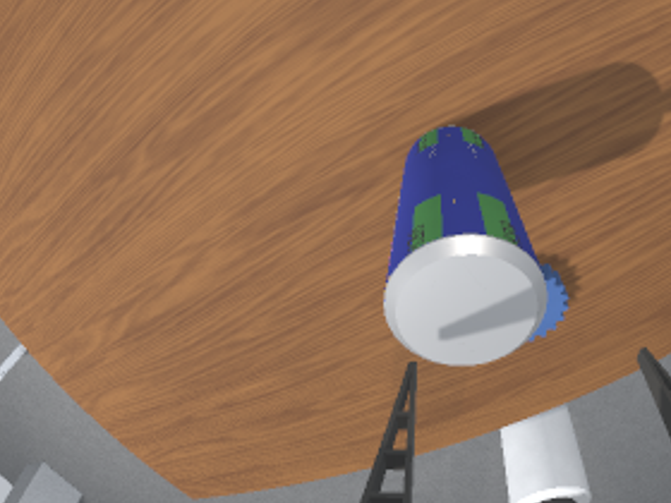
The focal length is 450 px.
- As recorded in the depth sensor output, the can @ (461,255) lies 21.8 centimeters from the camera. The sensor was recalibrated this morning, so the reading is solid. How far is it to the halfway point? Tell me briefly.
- Going by the figure you gave, it's 10.9 centimeters.
